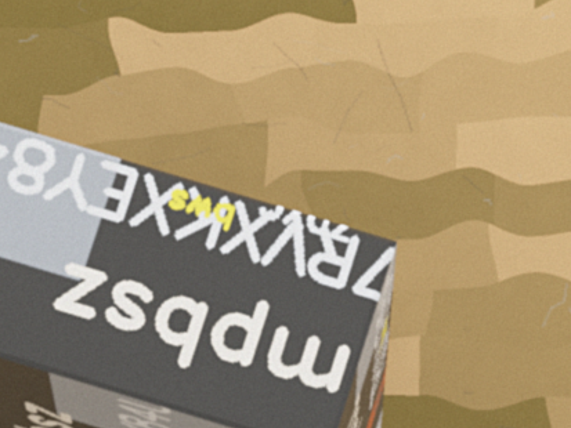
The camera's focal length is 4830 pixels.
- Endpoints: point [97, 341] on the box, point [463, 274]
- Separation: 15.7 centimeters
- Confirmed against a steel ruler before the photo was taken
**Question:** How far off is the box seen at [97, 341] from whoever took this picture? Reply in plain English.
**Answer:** 63.9 centimeters from the camera.

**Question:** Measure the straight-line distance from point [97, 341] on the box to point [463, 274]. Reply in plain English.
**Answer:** It comes to 15.7 centimeters.

